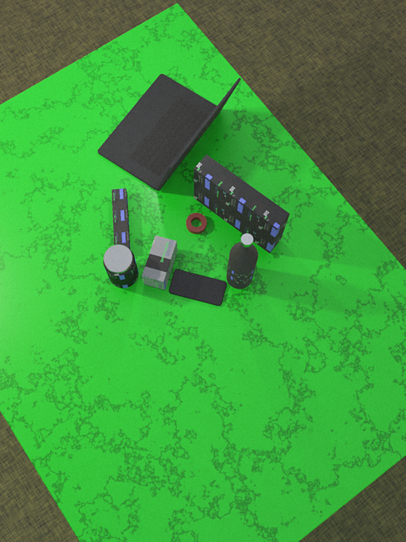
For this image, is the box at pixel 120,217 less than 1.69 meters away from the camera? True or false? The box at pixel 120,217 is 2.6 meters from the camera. false
